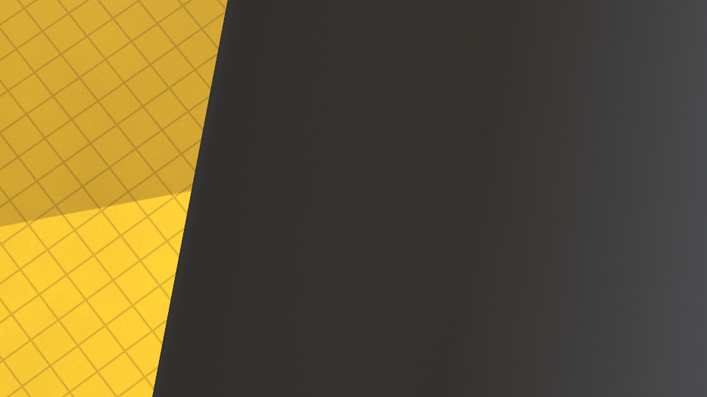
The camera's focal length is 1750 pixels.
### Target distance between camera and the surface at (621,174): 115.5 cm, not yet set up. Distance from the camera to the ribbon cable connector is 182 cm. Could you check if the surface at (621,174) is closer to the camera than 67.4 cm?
yes

